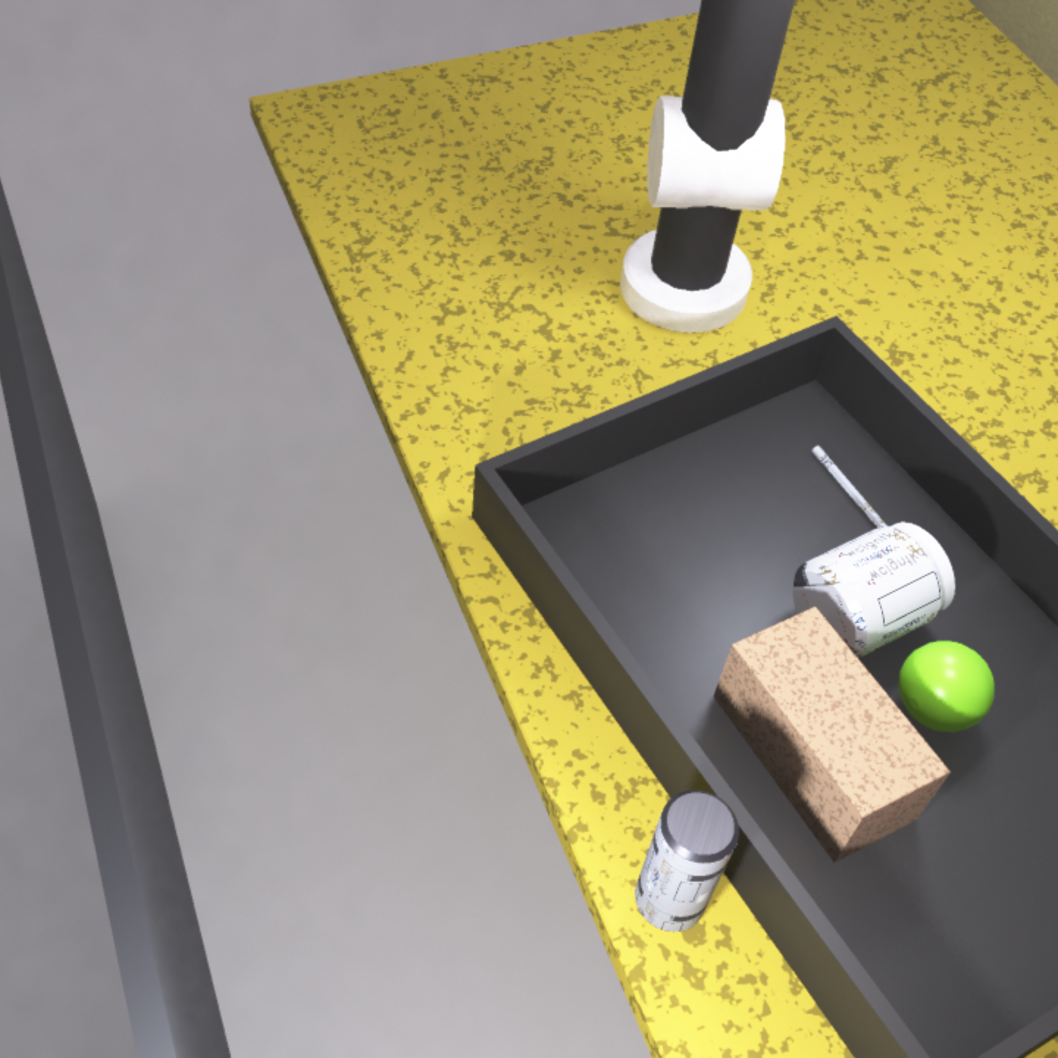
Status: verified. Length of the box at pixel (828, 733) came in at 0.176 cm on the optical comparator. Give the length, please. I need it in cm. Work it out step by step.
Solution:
0.176 cm can't be right, so I'll go by the picture.
Depth: about 102.3 cm
Edge pixels: (758, 634), (899, 827)
Apparent span = sqrt((899 - 758)^2 + (827 - 634)^2) = 239 px
Focal length: about 1330 px
Physical span = depth * apparent span / focal length = 102.3 * 239 / 1330 = 18.4 cm
